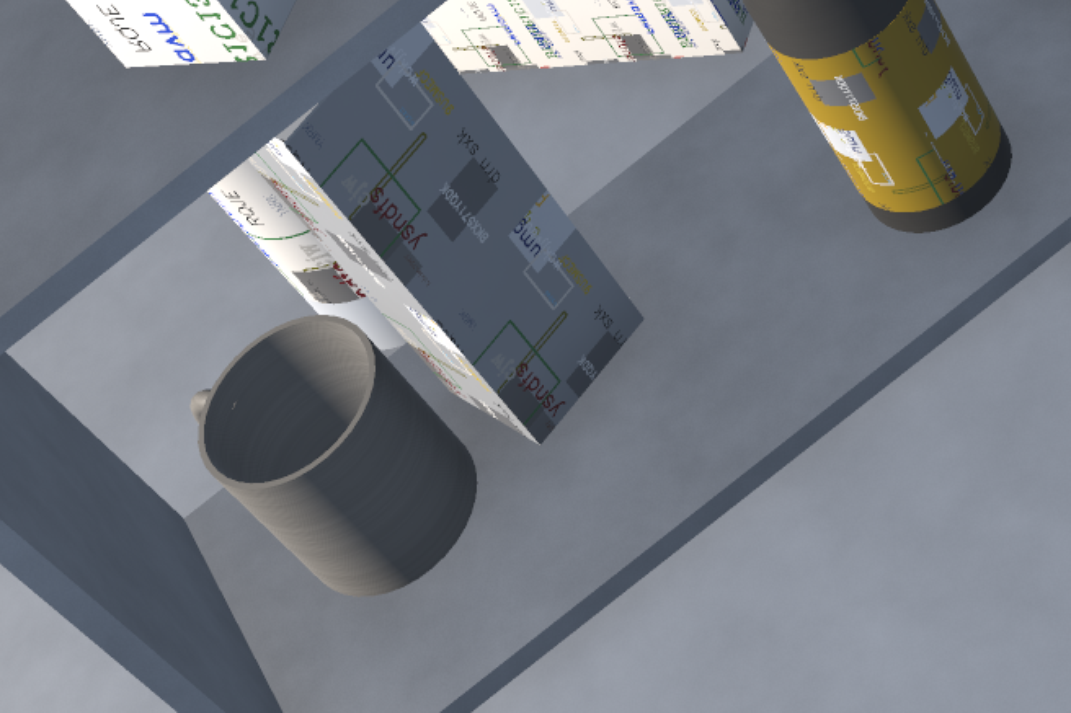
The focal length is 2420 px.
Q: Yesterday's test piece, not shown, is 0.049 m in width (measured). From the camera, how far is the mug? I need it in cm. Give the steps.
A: Physical size ≈ 8.6 cm
Endpoints: (266, 526), (412, 387)
Apparent size = sqrt((412 - 266)^2 + (526 - 387)^2) = 202 px
Distance from the camera = focal length * physical size / apparent size = 2420 * 8.6 / 202 = 103.0 cm
